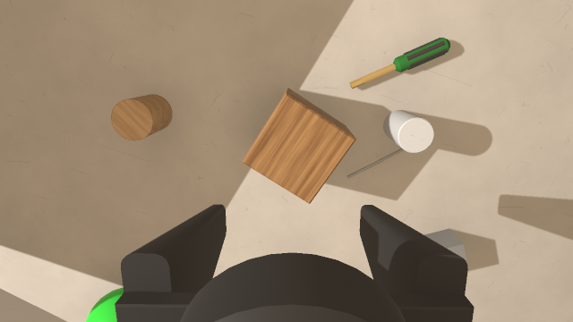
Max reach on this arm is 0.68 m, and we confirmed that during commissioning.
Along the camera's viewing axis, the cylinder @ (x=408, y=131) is 0.257 m out.
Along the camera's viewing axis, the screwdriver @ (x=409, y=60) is 0.276 m out.
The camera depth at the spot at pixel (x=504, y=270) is 0.337 m.
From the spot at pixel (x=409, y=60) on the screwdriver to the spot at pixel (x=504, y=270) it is 0.227 m.
